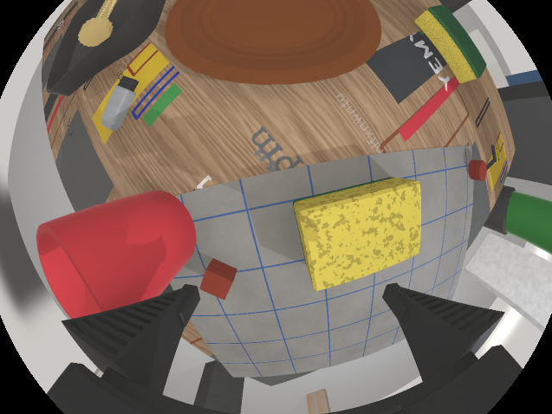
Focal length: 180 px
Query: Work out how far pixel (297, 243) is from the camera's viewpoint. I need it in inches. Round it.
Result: 6 in
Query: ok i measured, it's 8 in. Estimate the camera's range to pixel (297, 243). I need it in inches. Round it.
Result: 8 in
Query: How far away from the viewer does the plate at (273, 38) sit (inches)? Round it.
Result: 6 in
